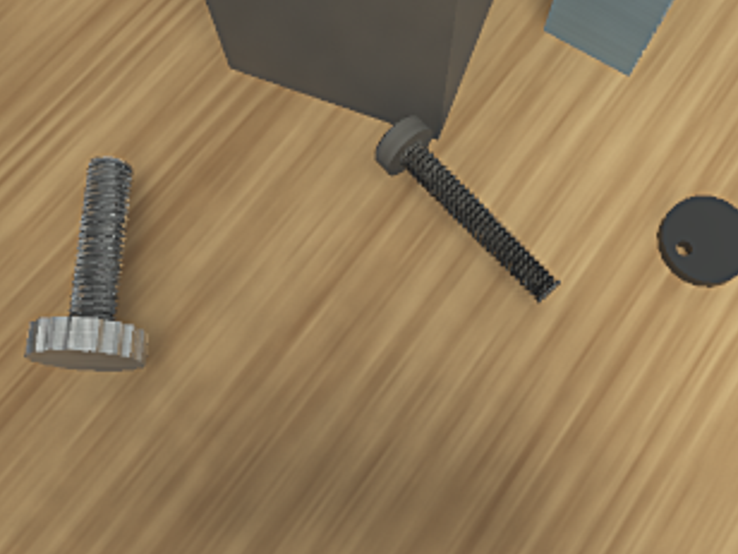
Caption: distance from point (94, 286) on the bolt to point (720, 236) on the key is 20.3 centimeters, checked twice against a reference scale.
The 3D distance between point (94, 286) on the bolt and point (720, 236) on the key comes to 20.3 centimeters.
